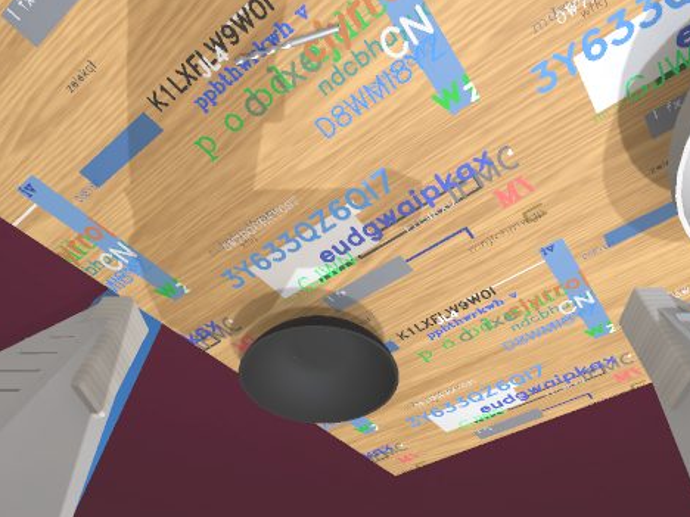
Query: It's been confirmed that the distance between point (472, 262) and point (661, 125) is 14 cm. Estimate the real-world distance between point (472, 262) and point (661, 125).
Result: Straight line: 14 cm.
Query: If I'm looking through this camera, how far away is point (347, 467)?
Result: Depth: 213 cm.
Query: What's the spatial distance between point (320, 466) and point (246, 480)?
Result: 38 cm
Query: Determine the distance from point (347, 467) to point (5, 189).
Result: Straight line: 212 cm.
